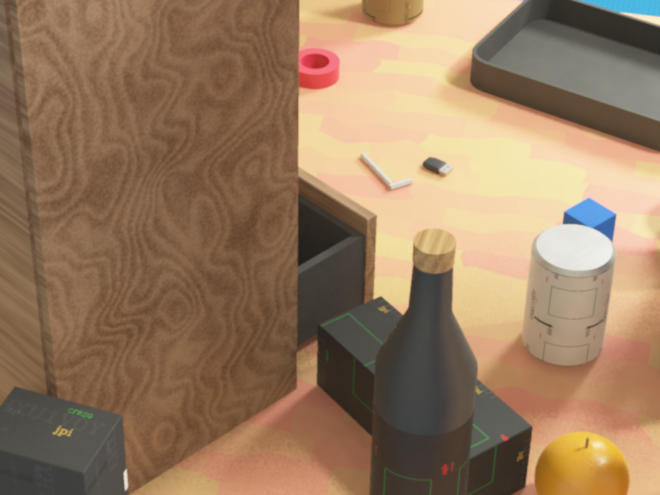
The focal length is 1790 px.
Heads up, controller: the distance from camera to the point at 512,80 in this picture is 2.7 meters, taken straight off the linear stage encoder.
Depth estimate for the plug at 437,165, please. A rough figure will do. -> Approximately 2.6 meters.
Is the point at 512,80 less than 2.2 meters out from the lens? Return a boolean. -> False
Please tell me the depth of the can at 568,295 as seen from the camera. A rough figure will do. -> Approximately 2.2 meters.
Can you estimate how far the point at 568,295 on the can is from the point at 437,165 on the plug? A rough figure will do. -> Approximately 0.5 meters.
